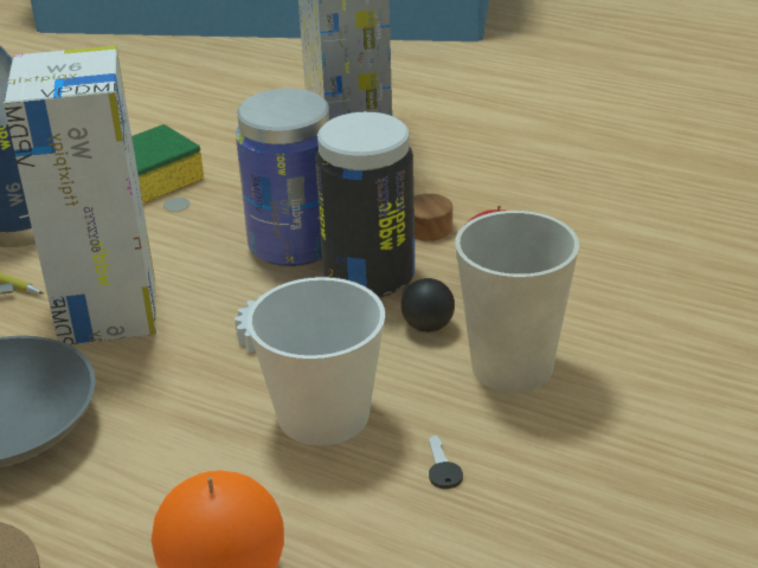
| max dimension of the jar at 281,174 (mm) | 137 |
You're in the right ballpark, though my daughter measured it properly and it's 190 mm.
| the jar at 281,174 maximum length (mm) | 190 |
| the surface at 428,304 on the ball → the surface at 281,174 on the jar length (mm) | 215 |
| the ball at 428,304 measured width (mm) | 53 |
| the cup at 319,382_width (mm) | 109 |
